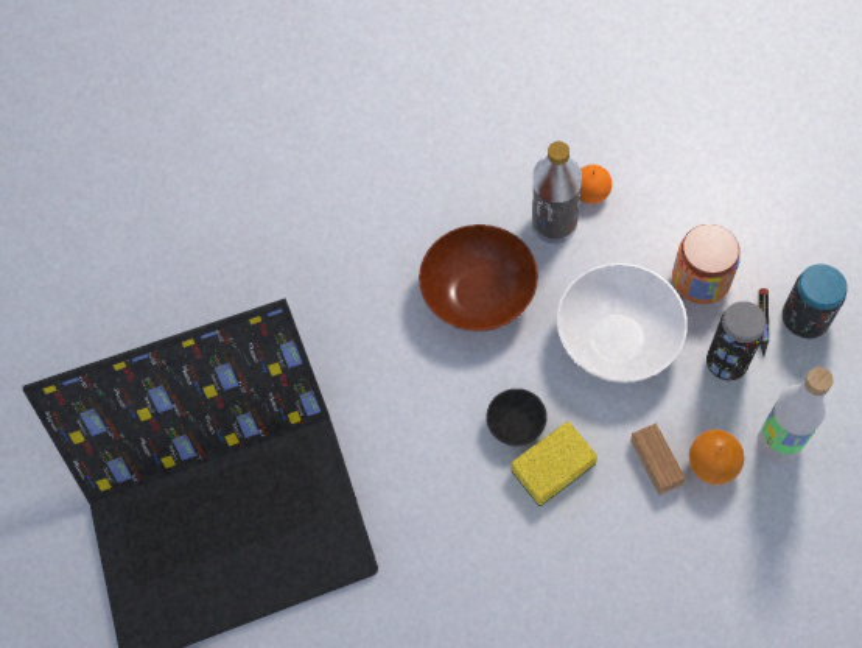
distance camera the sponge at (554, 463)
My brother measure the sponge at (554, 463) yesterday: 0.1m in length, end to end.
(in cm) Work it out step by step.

Actual span = 10.0 cm (as stated)
Endpoints: (523, 486), (583, 440)
Span in the image = sqrt((583 - 523)^2 + (486 - 440)^2) = 76 px
Focal length: about 1080 px
Depth = focal length * actual span / span in the image = 1080 * 10.0 / 76 = 142.1 cm
